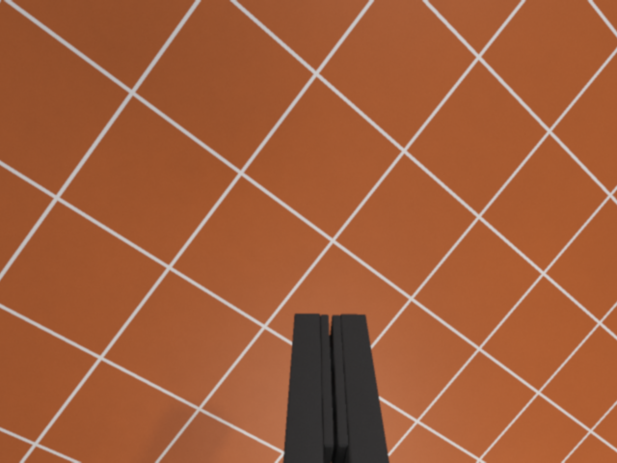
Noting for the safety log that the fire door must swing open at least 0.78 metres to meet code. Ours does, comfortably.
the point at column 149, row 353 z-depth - 0.208 metres
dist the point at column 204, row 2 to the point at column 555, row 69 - 0.151 metres
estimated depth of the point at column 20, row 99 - 0.172 metres
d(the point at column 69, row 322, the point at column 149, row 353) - 0.035 metres
